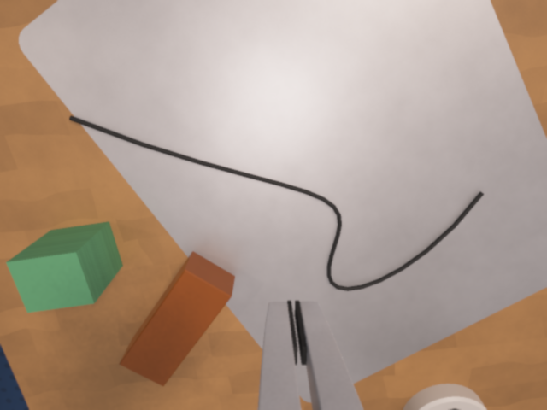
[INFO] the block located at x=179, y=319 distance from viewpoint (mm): 332
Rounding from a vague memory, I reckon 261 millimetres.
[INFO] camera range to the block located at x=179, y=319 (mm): 332
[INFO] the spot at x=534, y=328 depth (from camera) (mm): 383
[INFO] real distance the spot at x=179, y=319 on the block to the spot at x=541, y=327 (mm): 356
